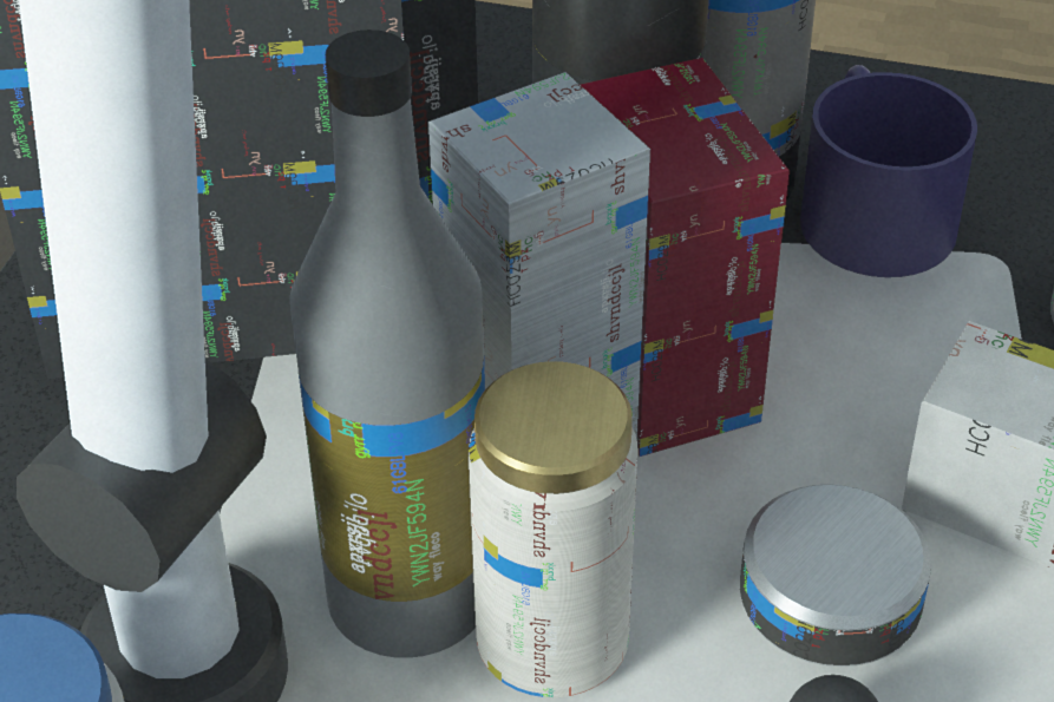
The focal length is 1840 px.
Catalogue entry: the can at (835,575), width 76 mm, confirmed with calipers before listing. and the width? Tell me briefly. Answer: 76 mm wide.
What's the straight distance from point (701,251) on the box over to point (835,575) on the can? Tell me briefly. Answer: Straight line: 144 mm.
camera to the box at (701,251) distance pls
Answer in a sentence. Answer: It's 770 mm away.
